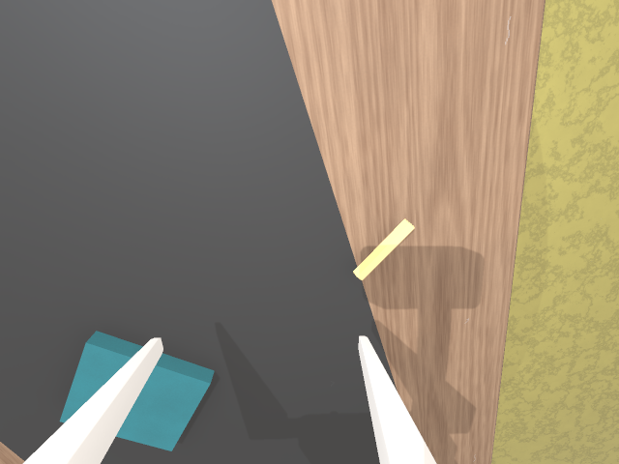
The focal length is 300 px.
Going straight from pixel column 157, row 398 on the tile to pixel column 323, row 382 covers 0.1 meters.
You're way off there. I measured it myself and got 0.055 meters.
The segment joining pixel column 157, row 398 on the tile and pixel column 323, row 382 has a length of 0.055 meters.
